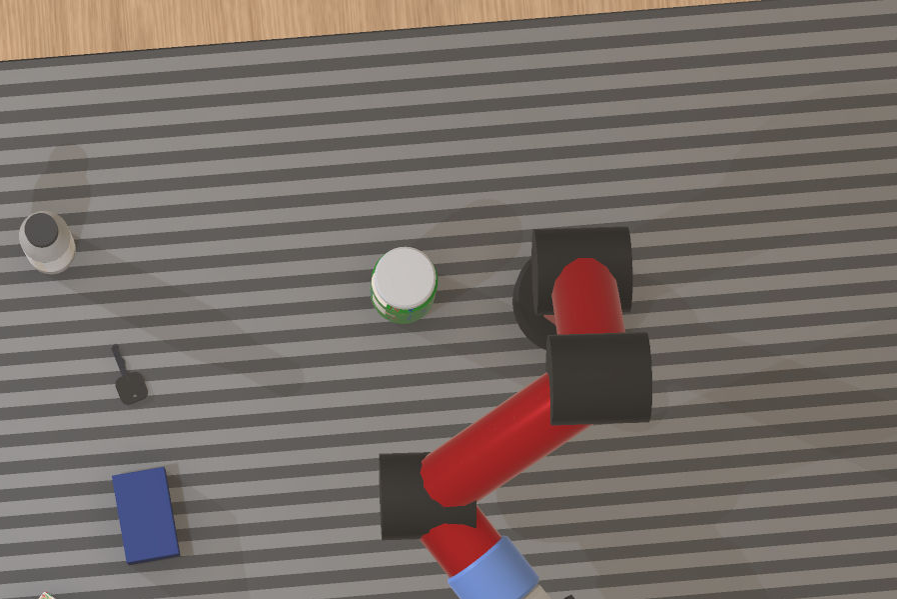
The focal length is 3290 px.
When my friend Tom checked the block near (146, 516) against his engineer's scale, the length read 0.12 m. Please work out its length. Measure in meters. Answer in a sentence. It's 0.12 m long.
